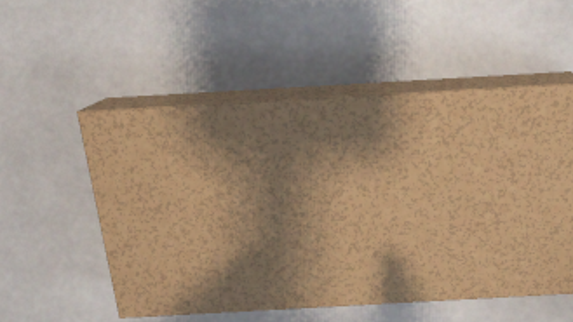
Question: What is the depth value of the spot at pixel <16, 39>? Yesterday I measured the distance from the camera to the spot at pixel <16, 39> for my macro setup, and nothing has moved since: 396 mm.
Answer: Relative to the camera, the spot at pixel <16, 39> sits at a depth of 396 mm.

